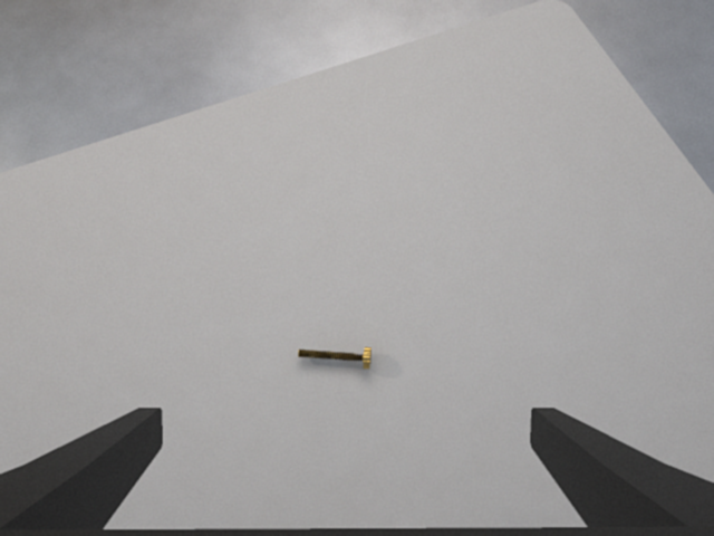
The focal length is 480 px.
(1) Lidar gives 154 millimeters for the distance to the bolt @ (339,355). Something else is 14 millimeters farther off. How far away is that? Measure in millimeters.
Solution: 168
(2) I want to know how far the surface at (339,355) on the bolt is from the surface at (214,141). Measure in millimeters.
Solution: 104
